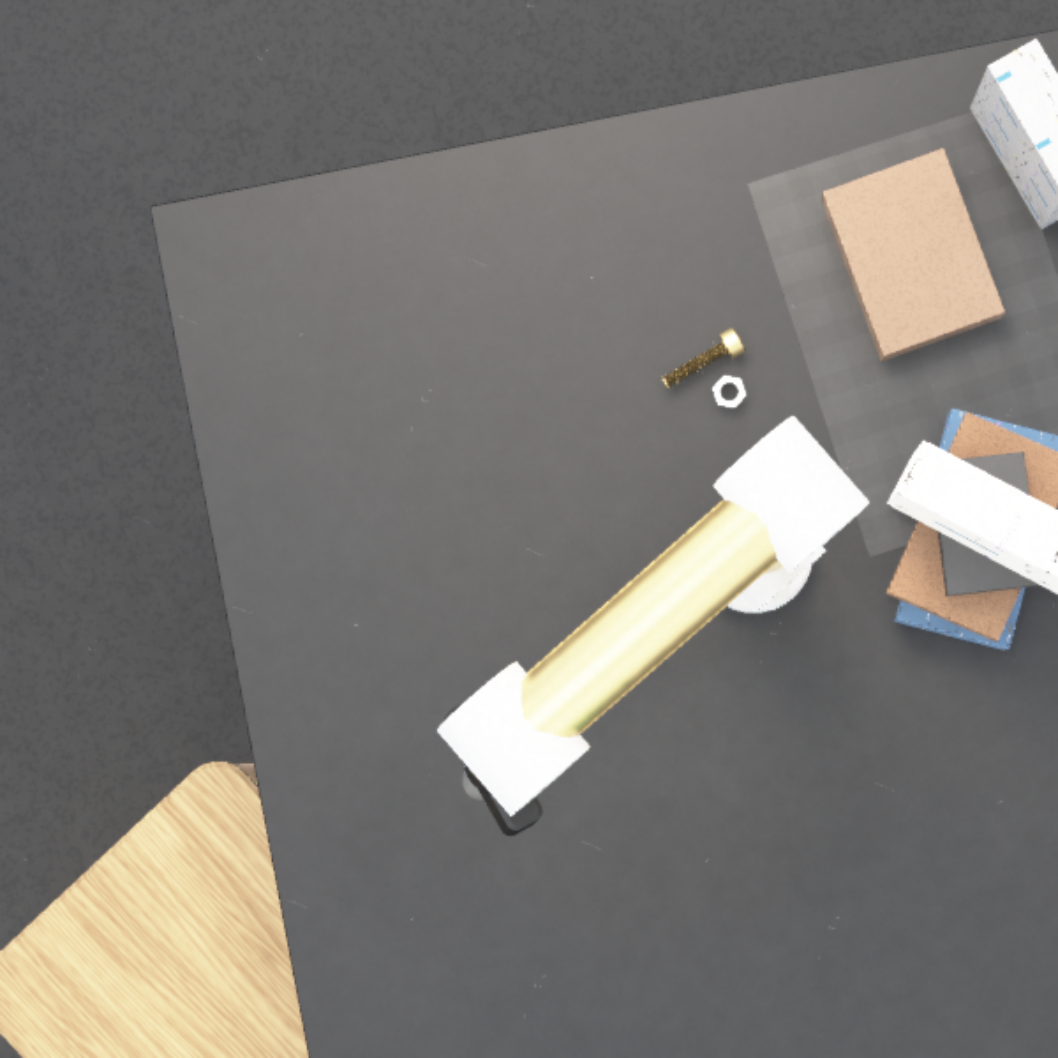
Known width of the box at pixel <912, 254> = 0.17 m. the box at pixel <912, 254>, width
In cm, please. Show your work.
Actual span = 17.0 cm (given)
So the width is 17.0 cm.
